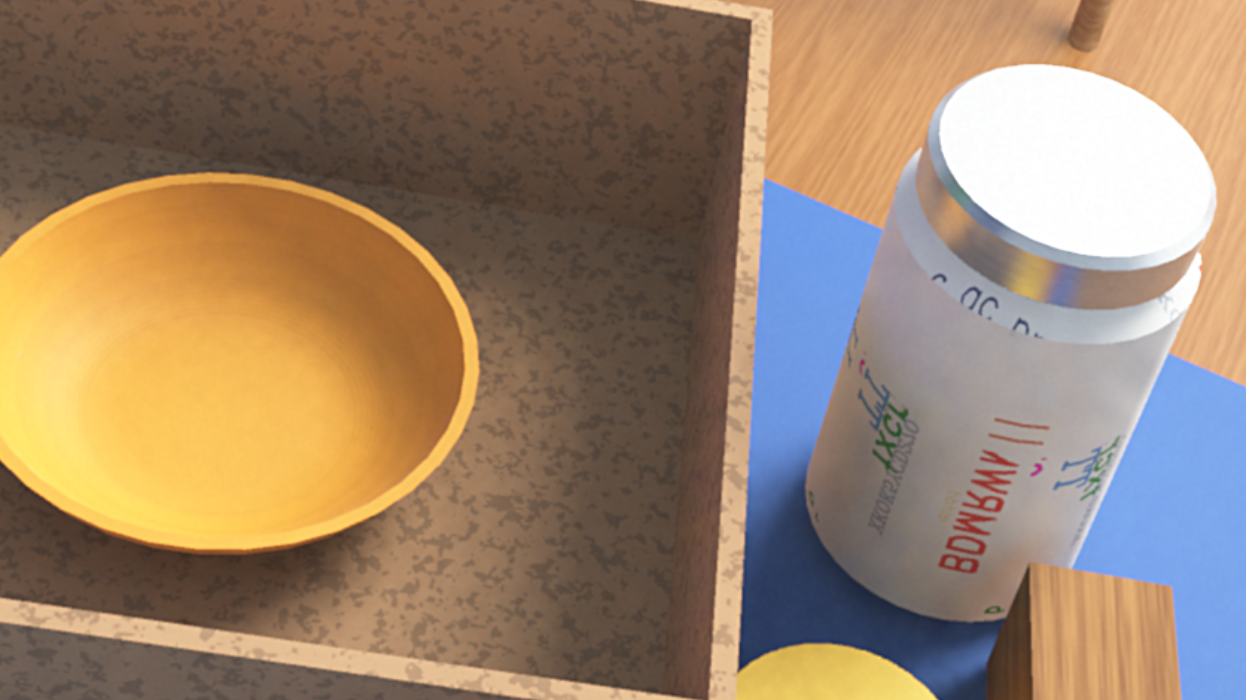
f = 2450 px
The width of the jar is 2.5 inches.
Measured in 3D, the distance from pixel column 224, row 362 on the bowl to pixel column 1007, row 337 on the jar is 7.2 inches.
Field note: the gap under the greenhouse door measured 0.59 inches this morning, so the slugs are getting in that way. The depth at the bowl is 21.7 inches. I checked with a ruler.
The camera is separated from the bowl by 21.7 inches.
